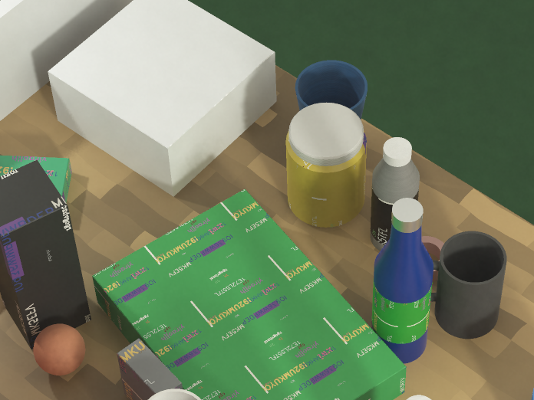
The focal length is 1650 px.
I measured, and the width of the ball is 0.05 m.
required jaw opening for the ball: 0.05 m.
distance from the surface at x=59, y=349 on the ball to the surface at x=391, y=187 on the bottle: 0.36 m.
